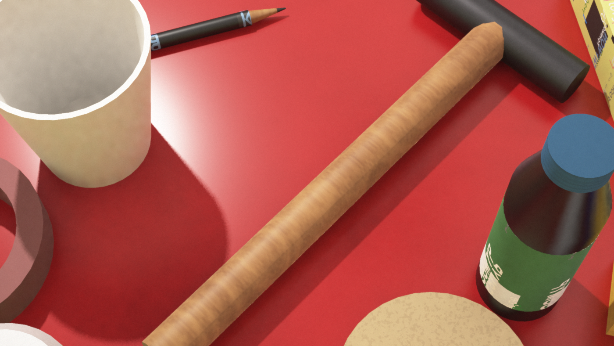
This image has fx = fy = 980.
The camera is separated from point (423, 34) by 59.9 centimeters.
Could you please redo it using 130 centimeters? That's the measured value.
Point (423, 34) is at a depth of 130 centimeters.
